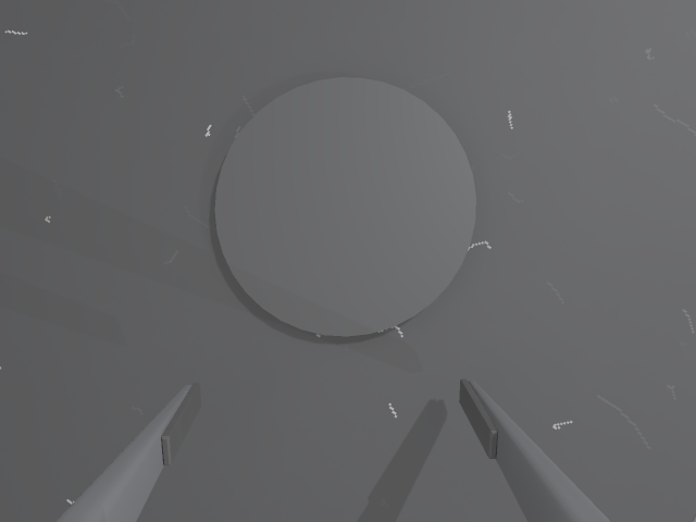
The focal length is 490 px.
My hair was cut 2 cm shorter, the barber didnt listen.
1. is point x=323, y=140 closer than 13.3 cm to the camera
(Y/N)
N.
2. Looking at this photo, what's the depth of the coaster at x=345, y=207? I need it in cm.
17.4 cm.
